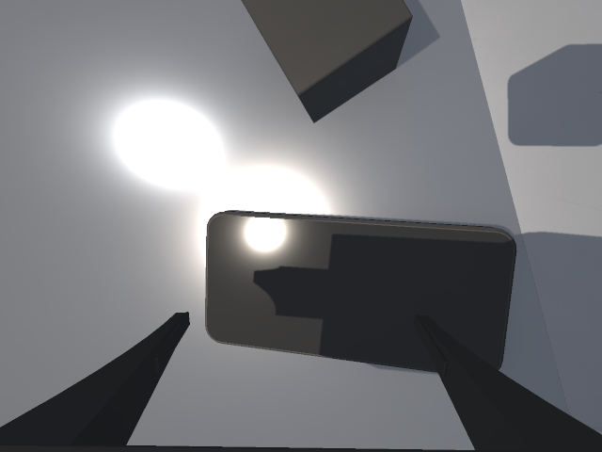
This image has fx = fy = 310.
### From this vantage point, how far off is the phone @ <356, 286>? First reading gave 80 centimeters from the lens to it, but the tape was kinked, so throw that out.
15 centimeters

